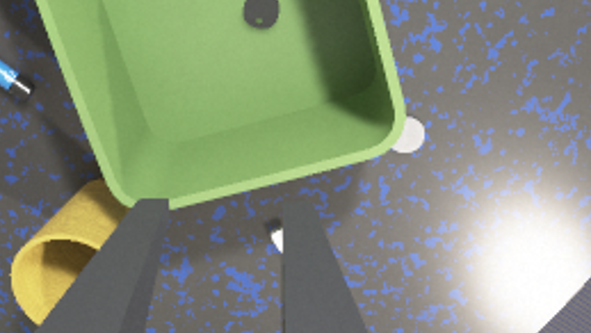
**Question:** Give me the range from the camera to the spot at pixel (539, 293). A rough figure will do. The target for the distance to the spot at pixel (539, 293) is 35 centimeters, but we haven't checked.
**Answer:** About 47 centimeters.

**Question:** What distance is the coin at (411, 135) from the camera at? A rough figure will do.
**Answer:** About 42 centimeters.

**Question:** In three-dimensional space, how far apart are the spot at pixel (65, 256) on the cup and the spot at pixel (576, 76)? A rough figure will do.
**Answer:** About 34 centimeters.

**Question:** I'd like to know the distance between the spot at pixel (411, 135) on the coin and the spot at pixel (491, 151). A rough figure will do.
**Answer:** About 5 centimeters.

